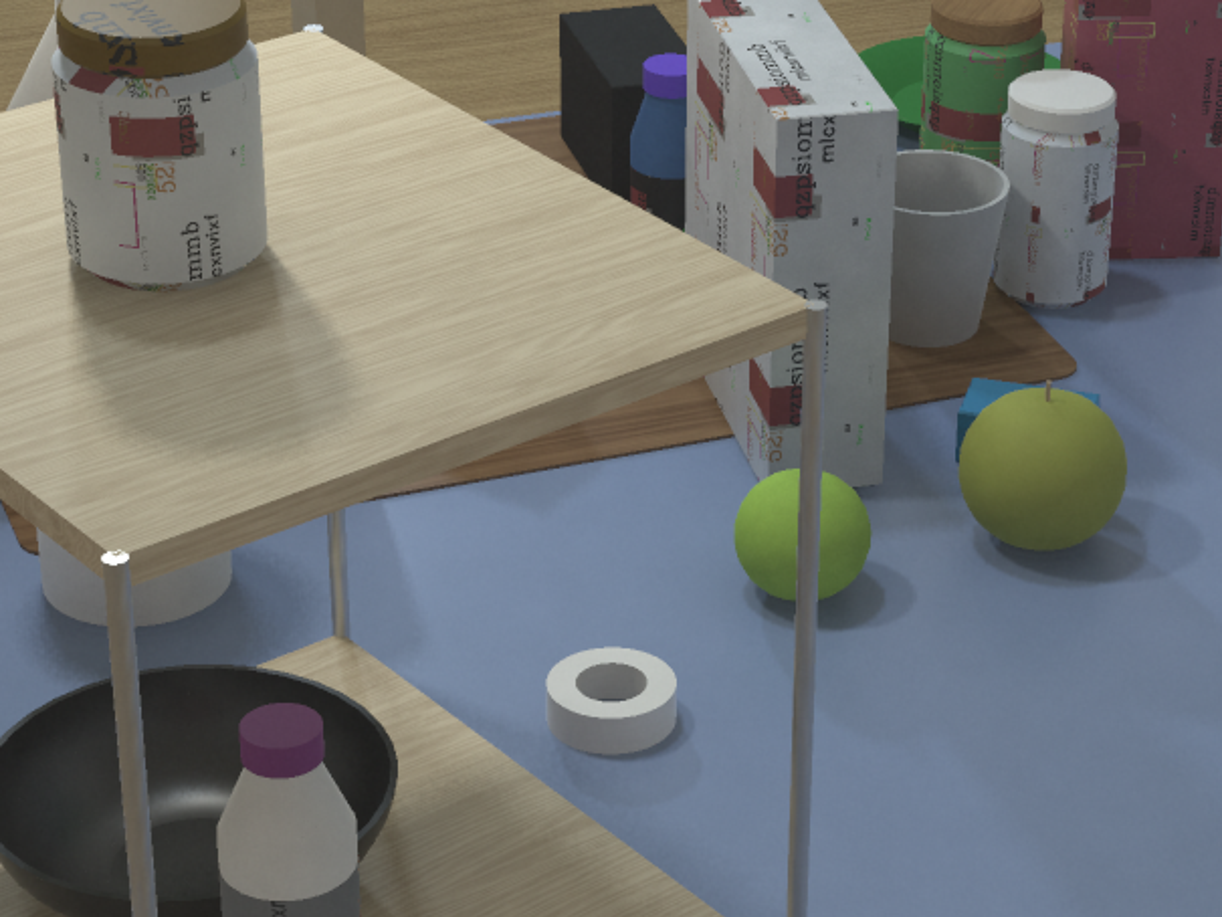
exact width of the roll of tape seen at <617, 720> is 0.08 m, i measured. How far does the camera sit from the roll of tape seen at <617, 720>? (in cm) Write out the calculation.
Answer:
Actual size = 8.0 cm, as given
Opposite edges: (548, 700), (675, 700)
Apparent size = 675 - 548 = 127 px
Focal length ≈ 3490 px
Depth = focal length * actual size / apparent size = 3490 * 8.0 / 127 = 219.8 cm
